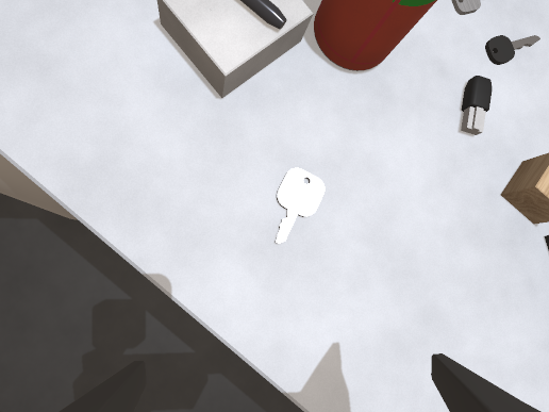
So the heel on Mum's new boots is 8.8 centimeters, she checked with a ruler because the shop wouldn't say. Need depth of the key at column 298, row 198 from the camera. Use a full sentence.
The key at column 298, row 198 has a depth from the camera of 24.6 centimeters.

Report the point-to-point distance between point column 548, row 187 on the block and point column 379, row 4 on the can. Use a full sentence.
The direct distance between point column 548, row 187 on the block and point column 379, row 4 on the can works out to 14.9 centimeters.

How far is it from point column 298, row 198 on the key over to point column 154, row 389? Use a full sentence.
A string stretched from point column 298, row 198 on the key to point column 154, row 389 would measure 73.5 centimeters.

